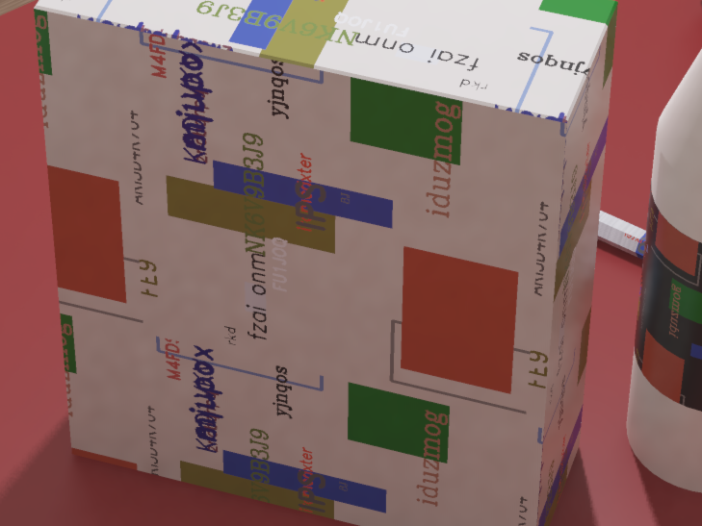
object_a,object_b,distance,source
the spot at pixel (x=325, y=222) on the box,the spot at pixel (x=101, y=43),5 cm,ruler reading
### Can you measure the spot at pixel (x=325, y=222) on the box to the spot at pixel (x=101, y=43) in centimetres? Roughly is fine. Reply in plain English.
Straight line: 5 cm.

